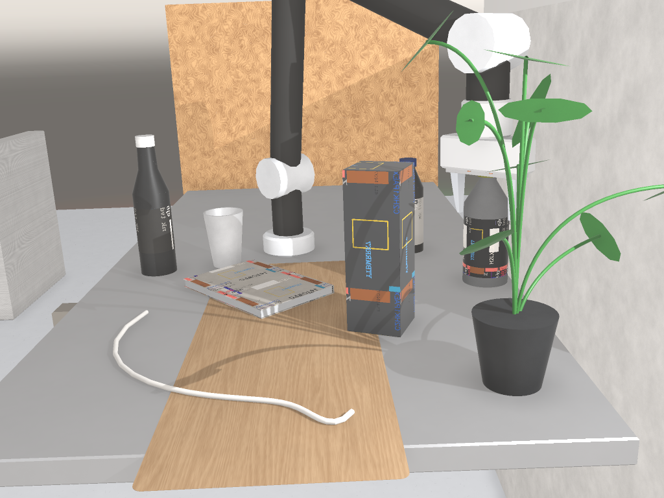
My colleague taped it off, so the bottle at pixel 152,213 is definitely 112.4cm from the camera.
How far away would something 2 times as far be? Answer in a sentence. It works out to 224.8cm.
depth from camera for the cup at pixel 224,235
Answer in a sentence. The distance from the camera to the cup at pixel 224,235 is 115.8cm.
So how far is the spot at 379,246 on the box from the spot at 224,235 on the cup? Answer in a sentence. The distance from the spot at 379,246 on the box to the spot at 224,235 on the cup is 39cm.
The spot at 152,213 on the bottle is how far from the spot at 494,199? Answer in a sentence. Measured point to point, the spot at 152,213 on the bottle and the spot at 494,199 are 54.4cm apart.
